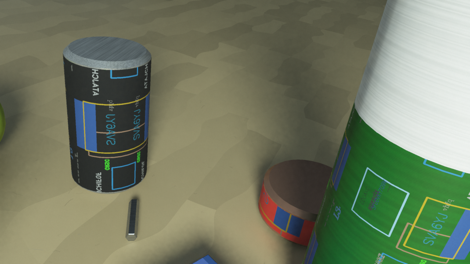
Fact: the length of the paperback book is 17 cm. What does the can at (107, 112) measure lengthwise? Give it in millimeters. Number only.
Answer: 132
